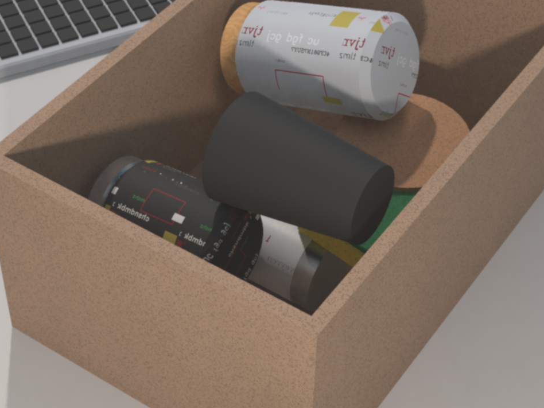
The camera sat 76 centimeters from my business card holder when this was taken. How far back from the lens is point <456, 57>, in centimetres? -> 106.6 cm.
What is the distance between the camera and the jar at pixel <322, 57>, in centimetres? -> 94.1 cm.
